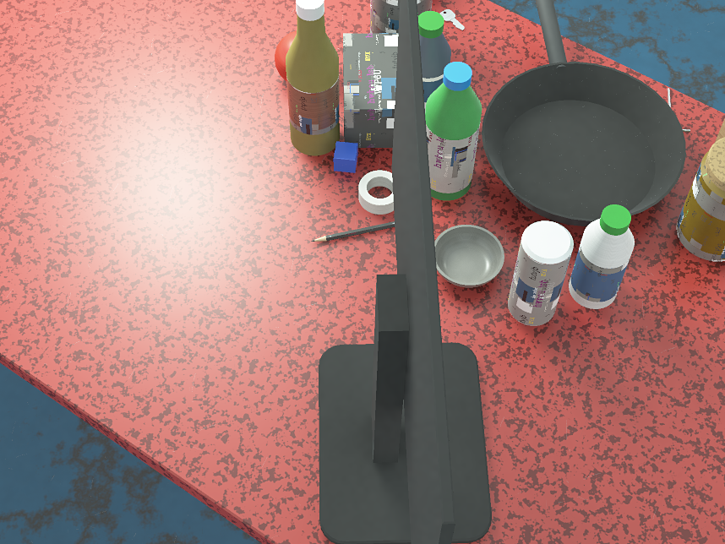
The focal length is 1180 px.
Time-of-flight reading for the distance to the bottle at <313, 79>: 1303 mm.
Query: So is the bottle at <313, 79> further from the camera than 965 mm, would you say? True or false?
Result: true
